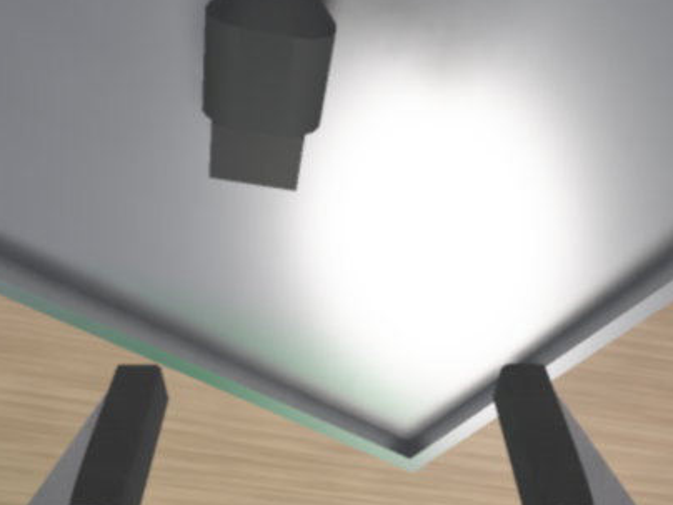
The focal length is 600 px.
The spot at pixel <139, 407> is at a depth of 10.3 cm.
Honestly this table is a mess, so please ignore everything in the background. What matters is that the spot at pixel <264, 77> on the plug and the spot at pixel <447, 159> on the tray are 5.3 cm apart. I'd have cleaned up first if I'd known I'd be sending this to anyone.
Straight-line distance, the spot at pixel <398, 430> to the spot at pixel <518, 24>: 14.7 cm.
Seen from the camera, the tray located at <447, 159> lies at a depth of 14.8 cm.
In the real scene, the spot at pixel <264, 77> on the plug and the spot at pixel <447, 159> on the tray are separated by 5.3 cm, point to point.
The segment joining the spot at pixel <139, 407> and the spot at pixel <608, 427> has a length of 18.4 cm.
